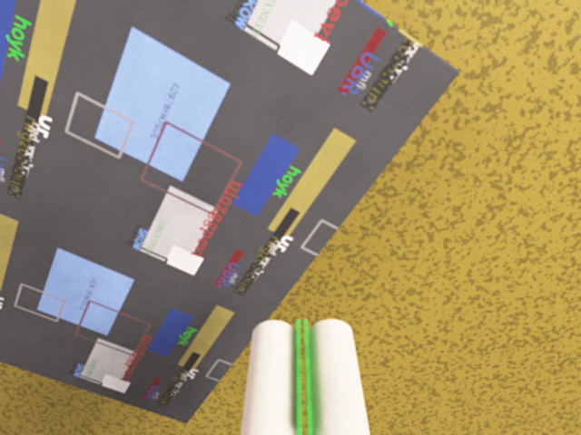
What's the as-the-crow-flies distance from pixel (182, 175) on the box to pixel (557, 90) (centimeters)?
Approximately 17.6 centimeters

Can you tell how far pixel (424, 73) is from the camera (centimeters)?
Approximately 13 centimeters

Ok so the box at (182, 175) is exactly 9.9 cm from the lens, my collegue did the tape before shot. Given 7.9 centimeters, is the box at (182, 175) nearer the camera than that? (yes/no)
No

